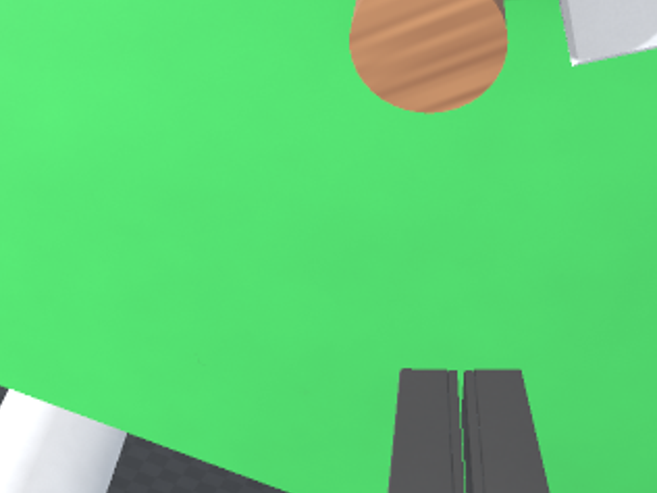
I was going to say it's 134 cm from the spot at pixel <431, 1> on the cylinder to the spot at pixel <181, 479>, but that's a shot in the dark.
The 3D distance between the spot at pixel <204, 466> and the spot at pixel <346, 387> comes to 154 cm.
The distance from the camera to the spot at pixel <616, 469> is 31 cm.
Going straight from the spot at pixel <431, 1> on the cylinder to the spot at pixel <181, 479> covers 175 cm.
